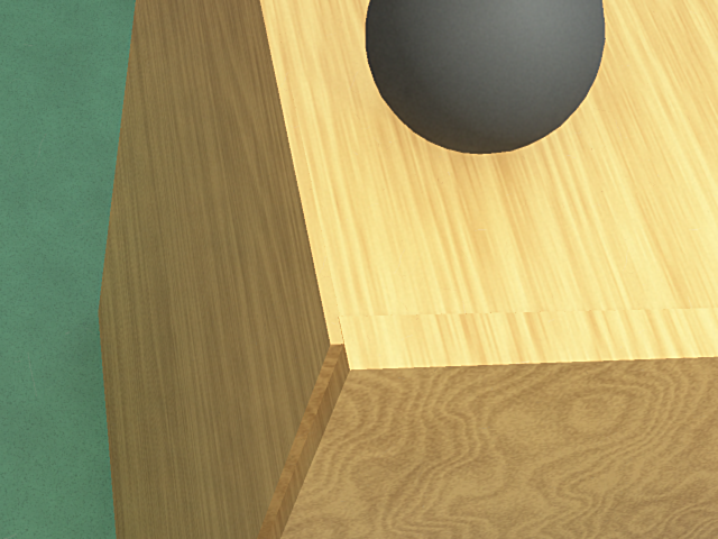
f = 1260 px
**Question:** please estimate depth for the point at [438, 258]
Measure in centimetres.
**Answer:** The camera sees the point at [438, 258] at a depth of 34 centimetres.

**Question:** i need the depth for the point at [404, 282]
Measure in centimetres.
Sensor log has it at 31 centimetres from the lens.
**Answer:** The depth of the point at [404, 282] is 31 centimetres.

